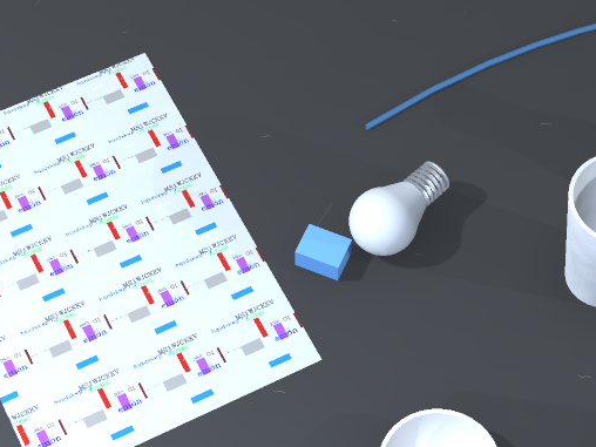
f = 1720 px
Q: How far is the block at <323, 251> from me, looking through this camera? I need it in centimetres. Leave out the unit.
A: 121.7
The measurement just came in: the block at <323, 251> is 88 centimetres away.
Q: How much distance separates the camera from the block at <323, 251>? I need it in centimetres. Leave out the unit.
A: 88
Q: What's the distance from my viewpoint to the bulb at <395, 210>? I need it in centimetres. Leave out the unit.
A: 86.8
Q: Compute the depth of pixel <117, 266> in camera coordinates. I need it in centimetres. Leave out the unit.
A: 89.1
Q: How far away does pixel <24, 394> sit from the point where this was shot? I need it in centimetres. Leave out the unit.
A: 85.4
